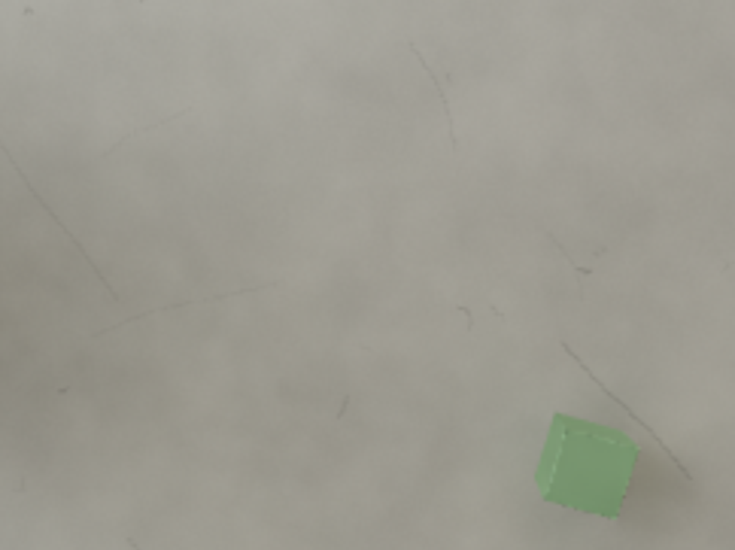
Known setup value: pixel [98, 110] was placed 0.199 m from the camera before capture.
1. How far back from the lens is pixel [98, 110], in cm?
19.9cm.
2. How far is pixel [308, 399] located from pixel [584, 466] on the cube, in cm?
Approx. 7.6cm.
